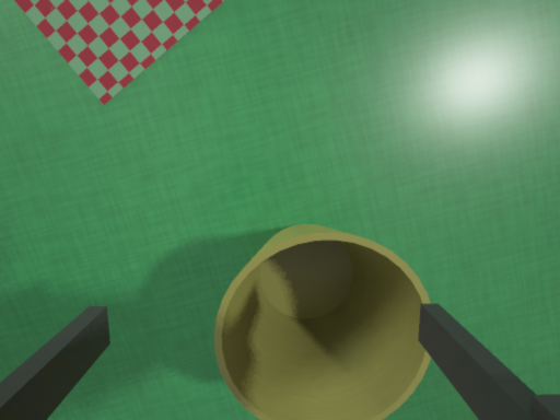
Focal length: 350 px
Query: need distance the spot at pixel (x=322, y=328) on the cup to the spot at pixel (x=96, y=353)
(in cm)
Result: 13.6
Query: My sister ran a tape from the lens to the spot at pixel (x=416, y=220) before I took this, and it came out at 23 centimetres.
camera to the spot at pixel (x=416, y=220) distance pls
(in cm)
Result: 23
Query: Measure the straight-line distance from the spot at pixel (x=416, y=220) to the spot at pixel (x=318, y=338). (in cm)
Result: 9.8
